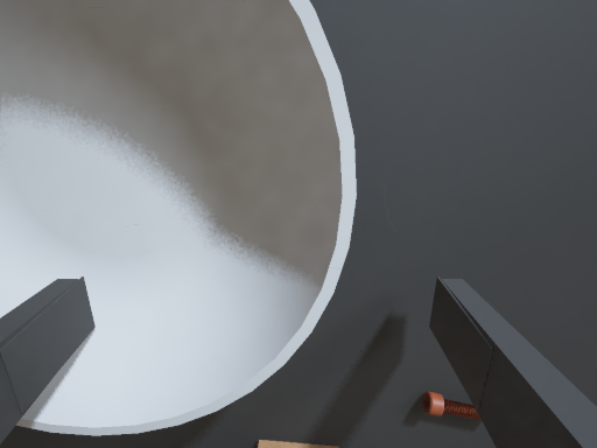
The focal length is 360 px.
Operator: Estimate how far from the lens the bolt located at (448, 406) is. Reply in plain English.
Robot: The camera sees the bolt located at (448, 406) at a depth of 132 mm.
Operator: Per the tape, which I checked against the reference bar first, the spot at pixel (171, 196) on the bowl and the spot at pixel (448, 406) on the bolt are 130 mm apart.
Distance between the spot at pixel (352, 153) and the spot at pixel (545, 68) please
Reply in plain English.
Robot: The straight-line distance between the spot at pixel (352, 153) and the spot at pixel (545, 68) is 72 mm.
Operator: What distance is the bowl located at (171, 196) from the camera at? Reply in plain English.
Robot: The bowl located at (171, 196) is at a depth of 115 mm.
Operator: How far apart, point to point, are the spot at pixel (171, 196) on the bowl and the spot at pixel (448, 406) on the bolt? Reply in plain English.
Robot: The 3D distance between the spot at pixel (171, 196) on the bowl and the spot at pixel (448, 406) on the bolt comes to 130 mm.
